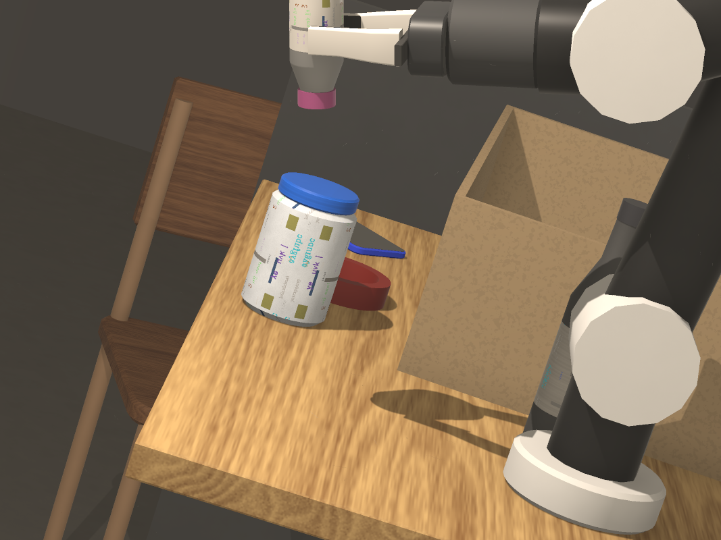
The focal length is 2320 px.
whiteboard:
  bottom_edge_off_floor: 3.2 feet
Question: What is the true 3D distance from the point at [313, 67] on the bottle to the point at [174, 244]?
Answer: I'd say 13.8 feet.

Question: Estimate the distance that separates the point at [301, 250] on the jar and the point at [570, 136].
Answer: Roughly 2 feet.

